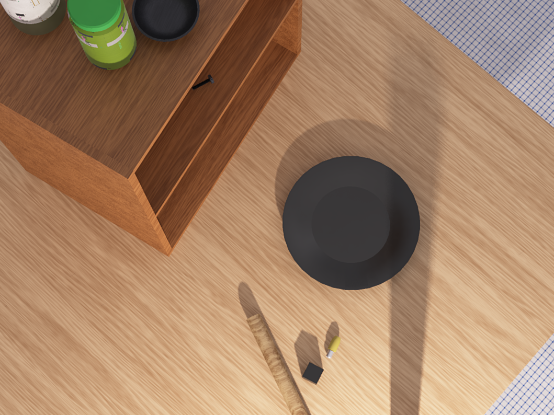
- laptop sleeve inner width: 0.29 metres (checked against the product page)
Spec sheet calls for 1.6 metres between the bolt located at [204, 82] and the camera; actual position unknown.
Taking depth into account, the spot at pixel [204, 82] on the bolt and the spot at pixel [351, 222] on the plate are 0.4 metres apart.
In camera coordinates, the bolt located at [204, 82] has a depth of 1.82 metres.
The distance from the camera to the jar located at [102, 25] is 1.42 metres.
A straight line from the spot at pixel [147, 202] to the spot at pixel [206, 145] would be 0.4 metres long.
